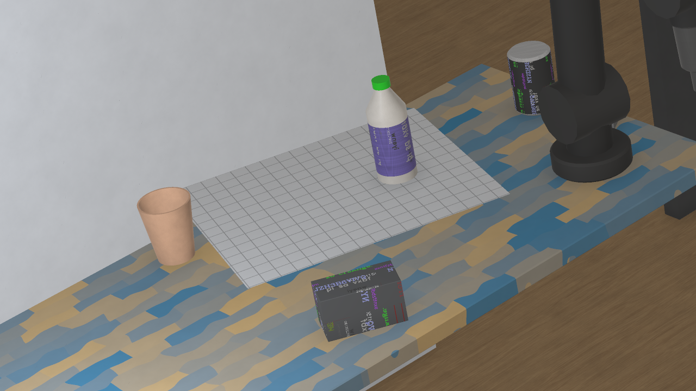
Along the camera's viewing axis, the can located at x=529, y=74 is 4.14 meters out.
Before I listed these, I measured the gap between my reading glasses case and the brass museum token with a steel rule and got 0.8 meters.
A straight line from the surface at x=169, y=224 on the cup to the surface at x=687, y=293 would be 1.47 meters long.
